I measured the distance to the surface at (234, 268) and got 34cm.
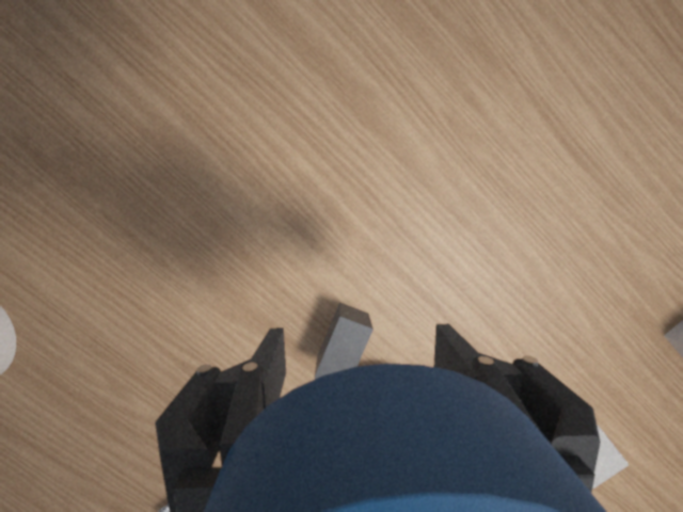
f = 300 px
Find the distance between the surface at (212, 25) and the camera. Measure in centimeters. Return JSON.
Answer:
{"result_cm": 29.9}
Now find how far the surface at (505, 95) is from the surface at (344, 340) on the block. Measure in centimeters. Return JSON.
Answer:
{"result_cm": 30.4}
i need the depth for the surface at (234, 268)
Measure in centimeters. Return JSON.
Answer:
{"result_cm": 34}
